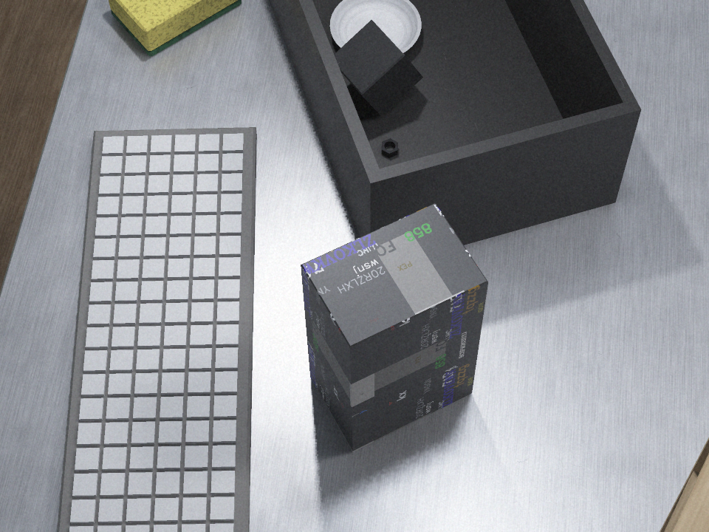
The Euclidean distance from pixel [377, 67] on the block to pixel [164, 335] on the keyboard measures 27 cm.
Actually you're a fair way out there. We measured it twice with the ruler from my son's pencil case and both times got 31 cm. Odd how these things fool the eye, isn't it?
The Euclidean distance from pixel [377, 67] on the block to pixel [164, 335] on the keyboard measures 31 cm.
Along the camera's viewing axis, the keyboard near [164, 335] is 118 cm out.
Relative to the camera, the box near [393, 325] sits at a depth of 99 cm.
